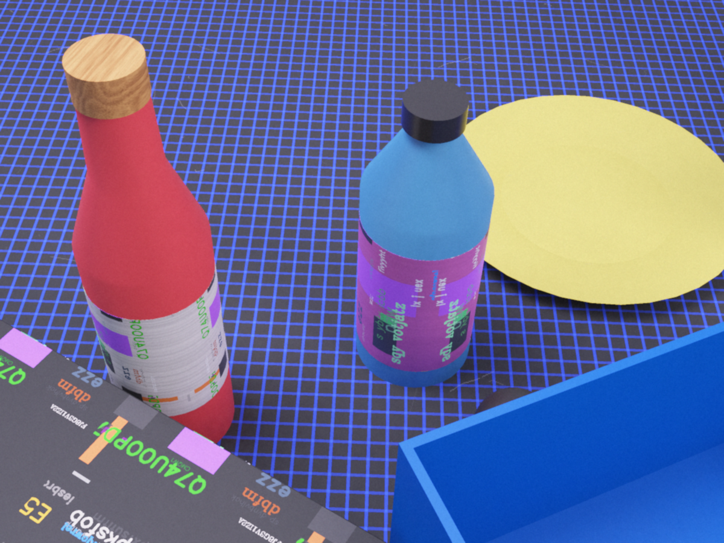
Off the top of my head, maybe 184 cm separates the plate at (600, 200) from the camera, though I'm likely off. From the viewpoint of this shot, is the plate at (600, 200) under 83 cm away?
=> yes
